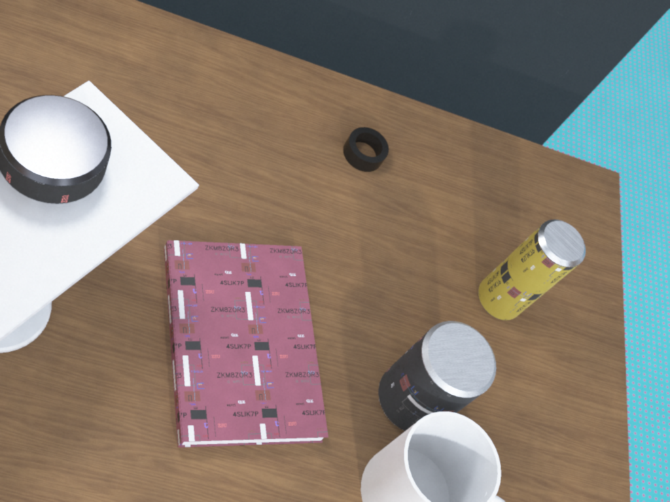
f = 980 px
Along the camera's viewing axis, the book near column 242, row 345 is 91.4 centimeters out.
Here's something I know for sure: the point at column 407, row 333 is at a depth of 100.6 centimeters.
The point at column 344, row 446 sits 92 centimeters from the camera.
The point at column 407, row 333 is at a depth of 100.6 centimeters.
